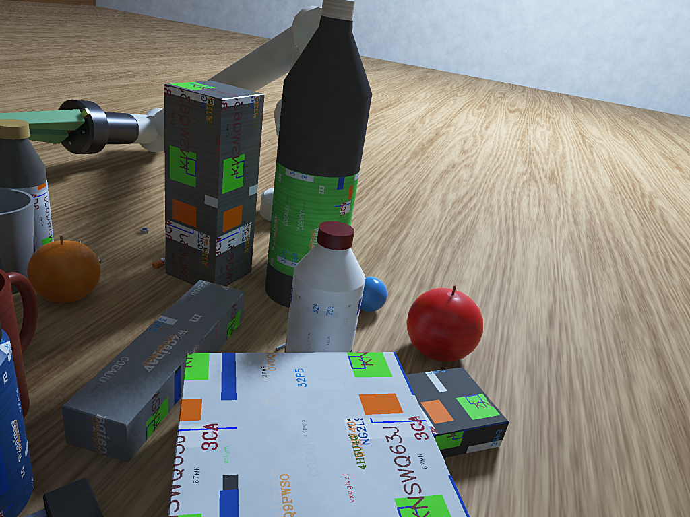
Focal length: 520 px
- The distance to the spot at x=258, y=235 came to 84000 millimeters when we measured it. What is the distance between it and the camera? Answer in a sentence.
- It looks closer to 729 millimeters, so I'd double-check that 84000 millimeters.
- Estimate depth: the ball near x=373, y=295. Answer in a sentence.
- I'd say 565 millimeters.
